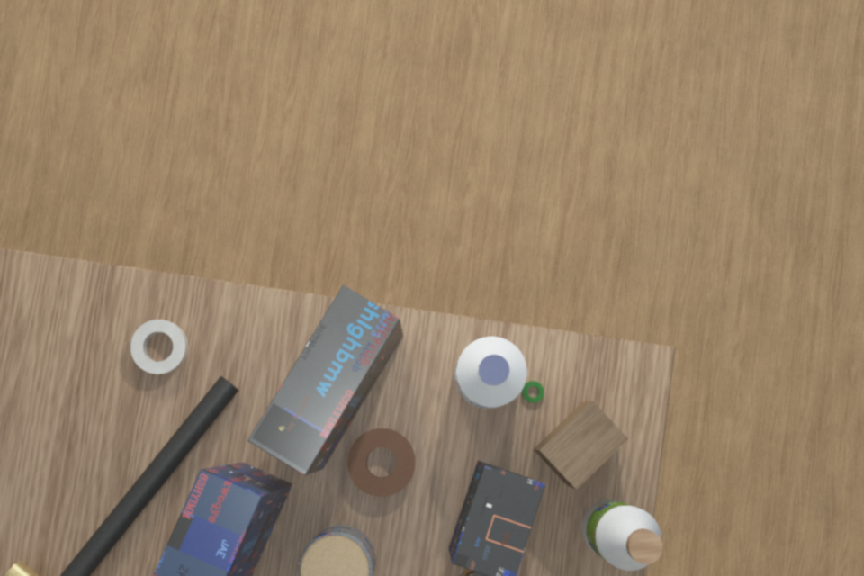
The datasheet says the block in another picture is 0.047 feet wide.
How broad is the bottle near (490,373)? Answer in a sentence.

The true width of the bottle near (490,373) is 0.2 feet.

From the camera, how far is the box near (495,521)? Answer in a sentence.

In camera coordinates, the box near (495,521) has a depth of 4.1 feet.

